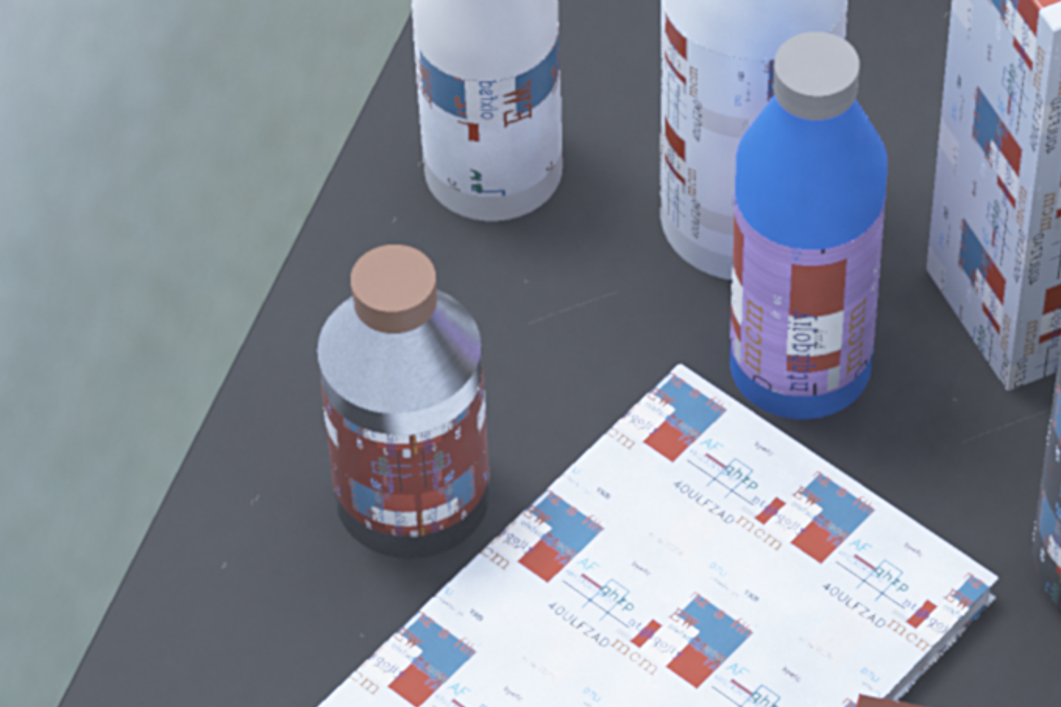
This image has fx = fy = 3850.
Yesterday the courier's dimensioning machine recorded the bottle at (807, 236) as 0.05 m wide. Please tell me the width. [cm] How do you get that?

Actual size = 5.0 cm (from the question)
Answer: 5.0 cm
